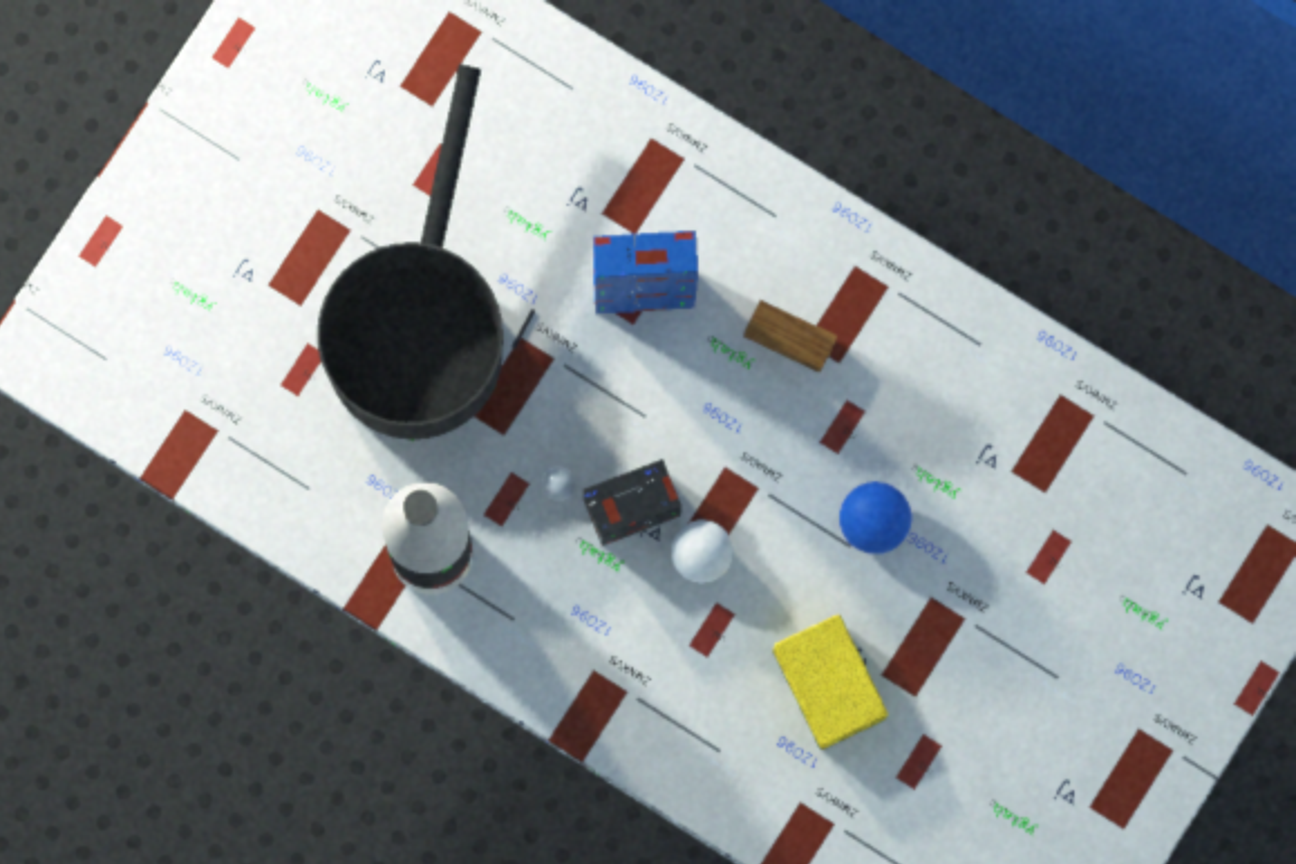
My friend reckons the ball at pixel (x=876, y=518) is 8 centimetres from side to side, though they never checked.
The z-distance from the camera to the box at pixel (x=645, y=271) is 420 centimetres.
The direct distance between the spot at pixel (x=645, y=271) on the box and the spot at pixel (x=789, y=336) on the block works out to 20 centimetres.
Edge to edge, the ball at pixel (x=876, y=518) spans 6 centimetres.
